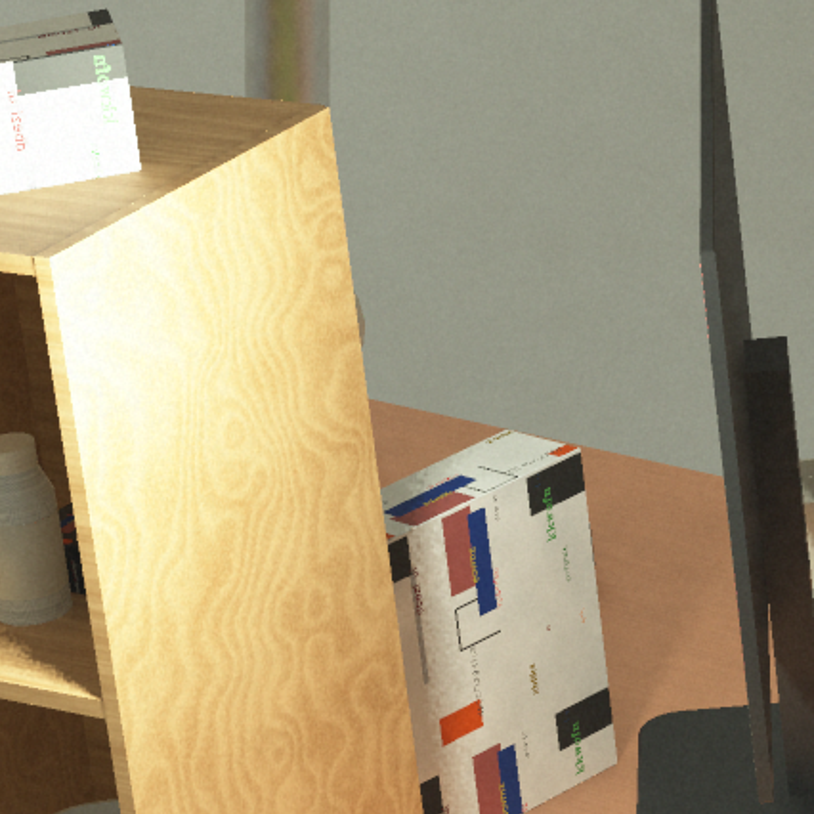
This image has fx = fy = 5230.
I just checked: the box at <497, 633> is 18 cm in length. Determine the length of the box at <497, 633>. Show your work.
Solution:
Actual size ≈ 18.0 cm (as stated)
No estimate is needed, so the answer is 18.0 cm.
